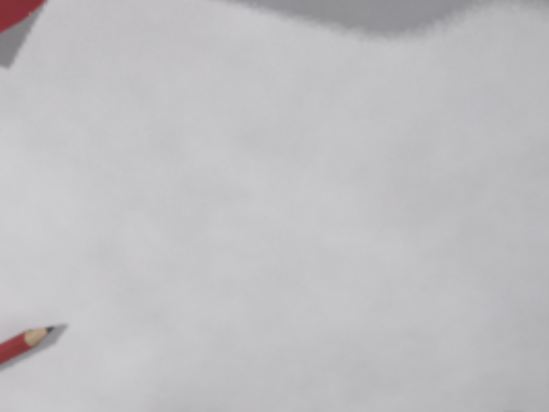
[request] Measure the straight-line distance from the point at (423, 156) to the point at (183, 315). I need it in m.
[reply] 0.132
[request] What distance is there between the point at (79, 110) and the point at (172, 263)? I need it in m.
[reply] 0.076
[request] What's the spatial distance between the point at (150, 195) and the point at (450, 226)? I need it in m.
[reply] 0.127
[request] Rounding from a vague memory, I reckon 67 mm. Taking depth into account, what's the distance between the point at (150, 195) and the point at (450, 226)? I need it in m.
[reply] 0.127
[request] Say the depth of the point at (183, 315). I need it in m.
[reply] 0.316
